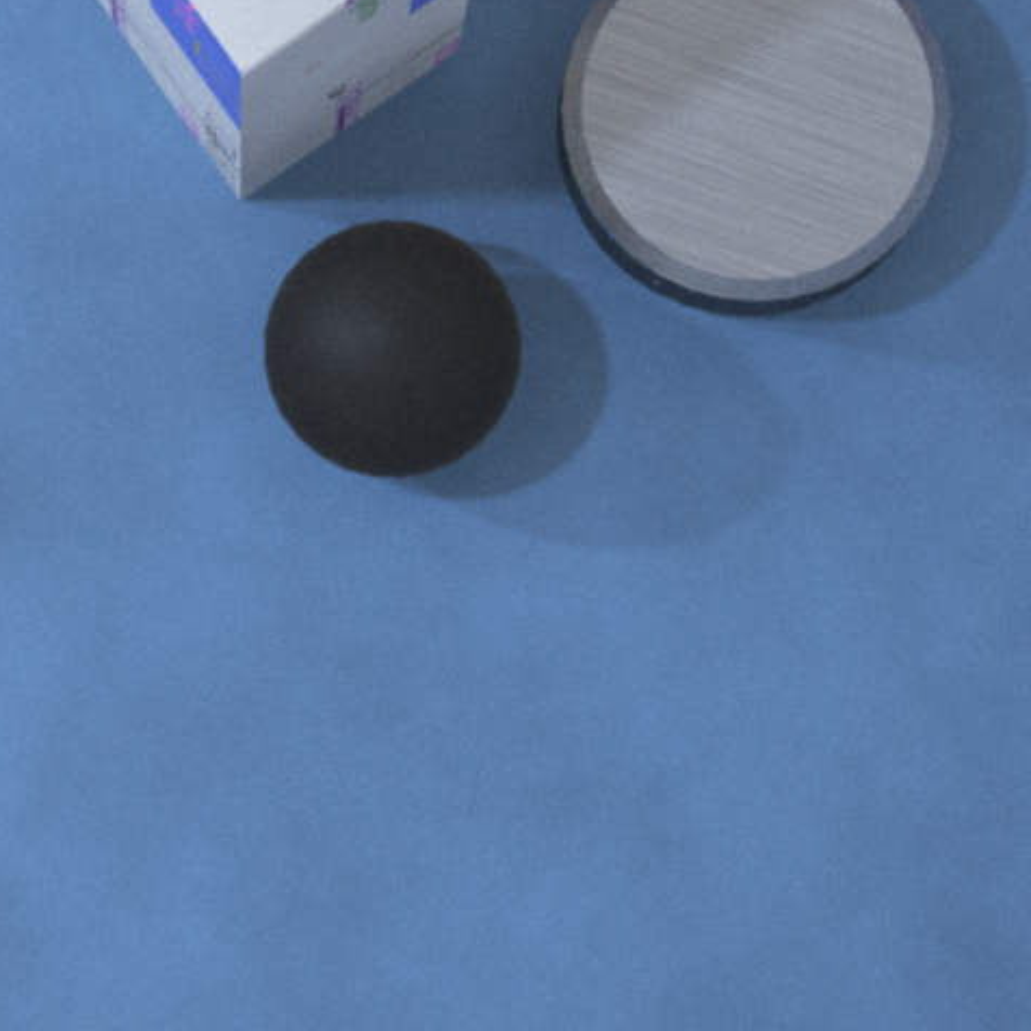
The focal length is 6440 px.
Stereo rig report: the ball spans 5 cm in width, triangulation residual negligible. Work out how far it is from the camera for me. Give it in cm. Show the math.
Real size: about 5.0 cm (as stated)
Edge pixels: (265, 348), (520, 348)
Size in the image = 520 - 265 = 255 px
Distance from the camera = focal length * real size / size in the image = 6440 * 5.0 / 255 = 126.3 cm
